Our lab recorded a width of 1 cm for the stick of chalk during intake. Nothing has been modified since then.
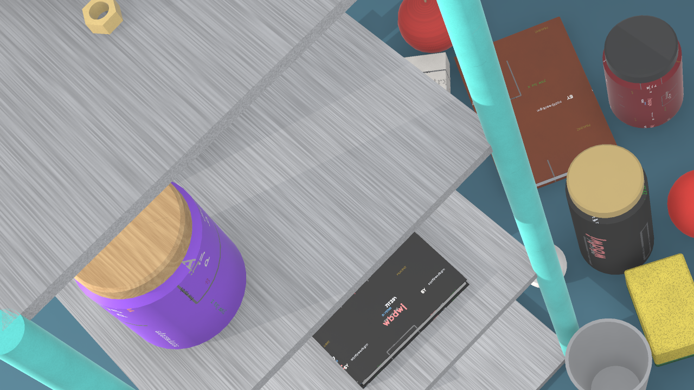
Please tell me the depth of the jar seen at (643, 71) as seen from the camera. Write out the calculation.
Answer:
True size ~ 7.2 cm
Opposite edges: (605, 75), (682, 67)
Size in pixels = sqrt((682 - 605)**2 + (75 - 67)**2) = 77 px
Focal length ~ 1240 px
Depth = focal length * true size / size in pixels = 1240 * 7.2 / 77 = 115.9 cm
